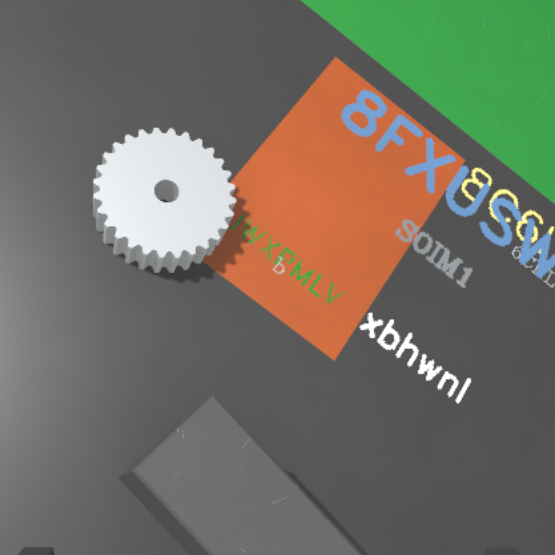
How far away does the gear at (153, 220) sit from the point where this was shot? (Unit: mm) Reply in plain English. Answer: Maybe 258 millimeters.
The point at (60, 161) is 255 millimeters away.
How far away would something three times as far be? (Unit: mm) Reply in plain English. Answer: That would be 765 millimeters.
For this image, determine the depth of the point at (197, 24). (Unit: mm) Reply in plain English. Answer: The camera is 288 millimeters from the point at (197, 24).
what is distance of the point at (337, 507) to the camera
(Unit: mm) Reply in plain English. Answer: The camera is 244 millimeters from the point at (337, 507).
